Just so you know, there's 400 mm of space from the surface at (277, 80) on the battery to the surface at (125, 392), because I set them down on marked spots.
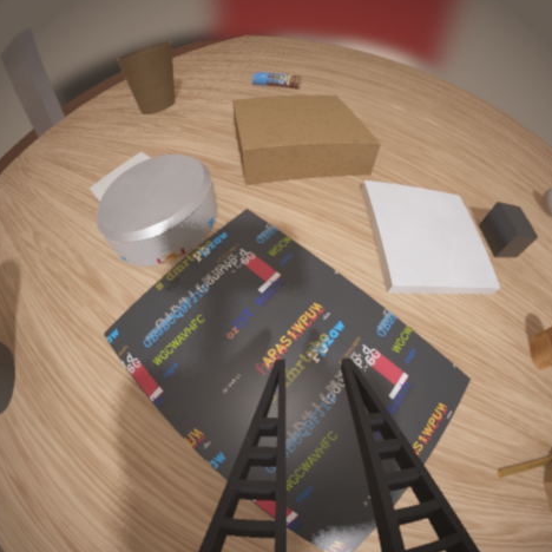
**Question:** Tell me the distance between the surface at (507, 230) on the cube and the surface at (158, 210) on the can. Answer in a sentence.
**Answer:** Taking depth into account, the surface at (507, 230) on the cube and the surface at (158, 210) on the can are 252 mm apart.

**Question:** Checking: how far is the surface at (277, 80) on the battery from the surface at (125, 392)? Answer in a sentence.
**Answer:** The straight-line distance between the surface at (277, 80) on the battery and the surface at (125, 392) is 400 mm.

